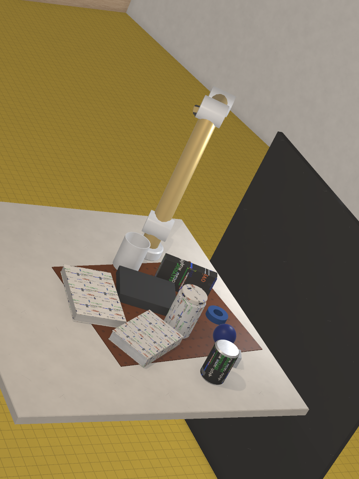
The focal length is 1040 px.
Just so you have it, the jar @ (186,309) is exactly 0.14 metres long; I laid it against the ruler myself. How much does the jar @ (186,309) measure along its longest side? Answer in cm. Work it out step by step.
Actual size ≈ 14.0 cm (as stated)
There's nothing to calculate: the length is 14.0 cm.
